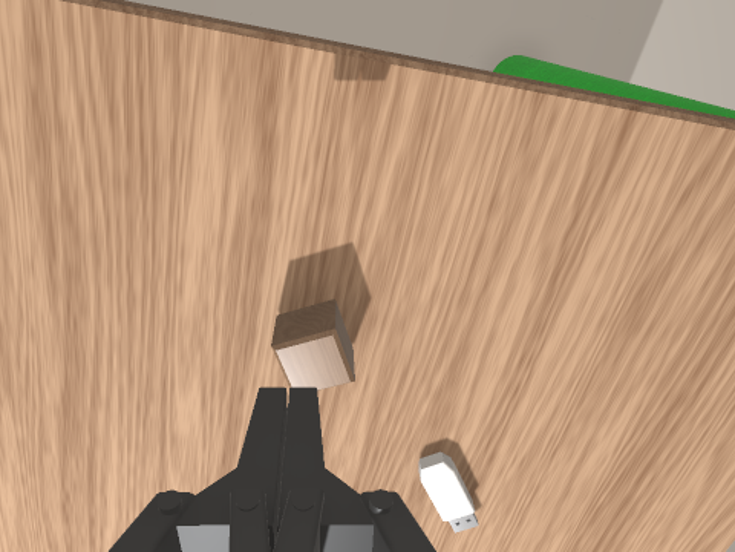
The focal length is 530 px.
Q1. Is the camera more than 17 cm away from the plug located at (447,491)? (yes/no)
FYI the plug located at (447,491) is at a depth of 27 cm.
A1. yes

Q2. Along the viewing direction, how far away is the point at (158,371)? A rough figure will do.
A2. 24 cm

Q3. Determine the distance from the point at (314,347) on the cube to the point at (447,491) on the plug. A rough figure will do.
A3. 12 cm

